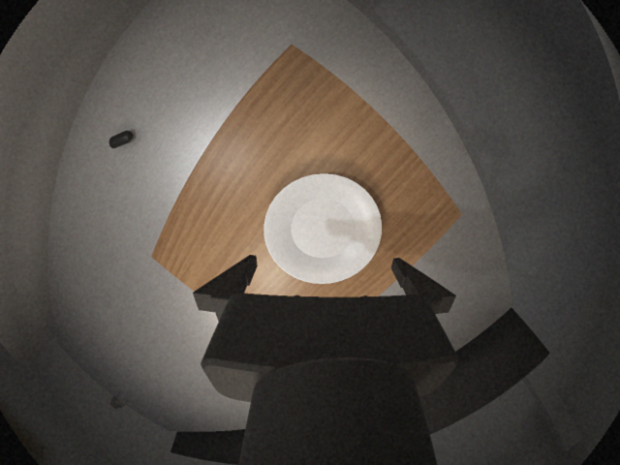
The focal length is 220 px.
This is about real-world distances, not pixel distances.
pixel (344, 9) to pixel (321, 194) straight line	24.6 centimeters
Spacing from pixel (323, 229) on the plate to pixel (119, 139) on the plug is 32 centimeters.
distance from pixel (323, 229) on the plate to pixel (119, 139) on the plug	32 centimeters
